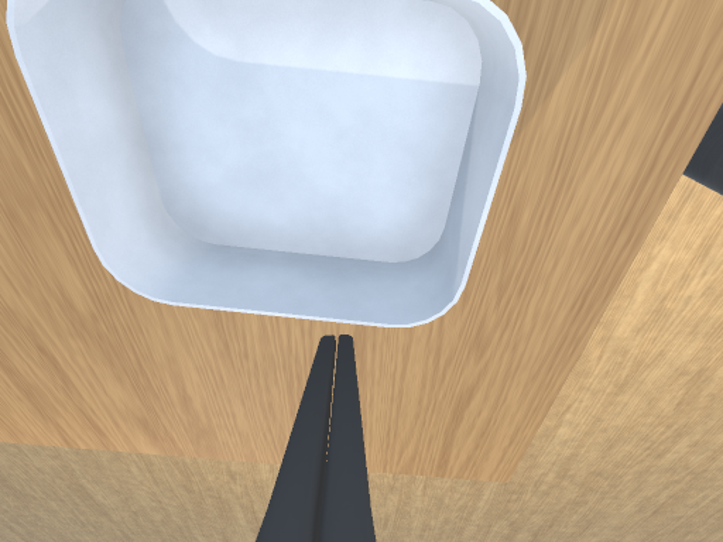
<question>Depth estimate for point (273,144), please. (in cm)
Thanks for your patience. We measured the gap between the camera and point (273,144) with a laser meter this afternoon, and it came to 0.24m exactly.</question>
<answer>24 centimeters</answer>
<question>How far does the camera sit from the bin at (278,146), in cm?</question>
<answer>24 centimeters</answer>
